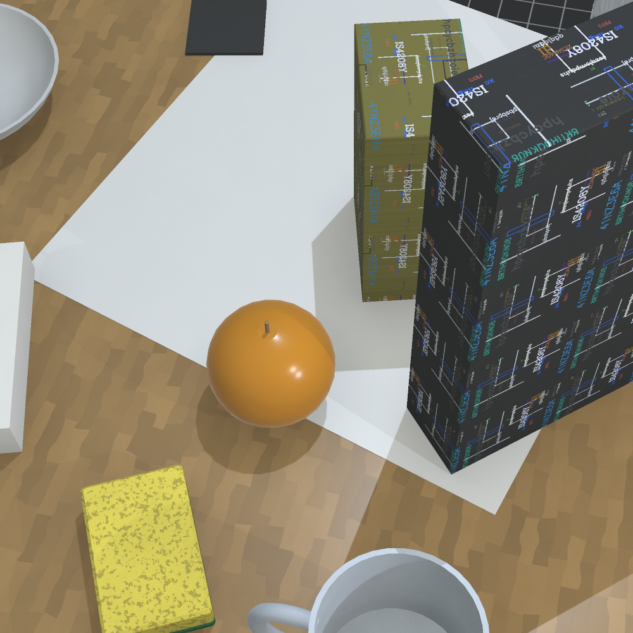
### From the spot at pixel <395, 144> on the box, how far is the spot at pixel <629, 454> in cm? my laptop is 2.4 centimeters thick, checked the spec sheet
24.8

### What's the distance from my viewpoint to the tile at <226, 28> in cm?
93.1

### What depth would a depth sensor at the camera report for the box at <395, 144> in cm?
64.8

